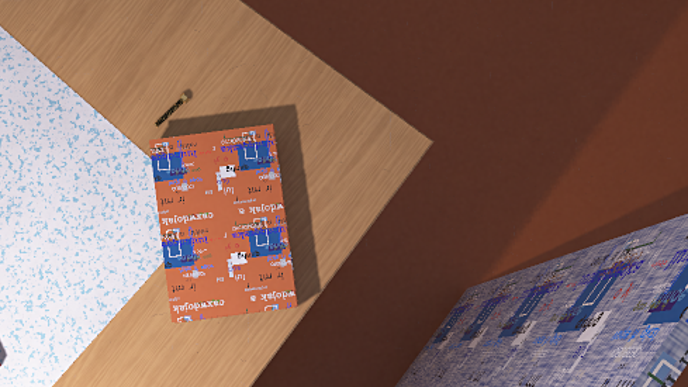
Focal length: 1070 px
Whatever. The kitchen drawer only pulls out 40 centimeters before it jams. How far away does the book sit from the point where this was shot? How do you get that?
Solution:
True span ≈ 17.8 cm
Endpoints: (211, 133), (234, 314)
Span in pixels = √((234 - 211)² + (314 - 133)²) = 182 px
Distance from the camera = focal length · true span / span in pixels = 1070 · 17.8 / 182 = 104.6 cm
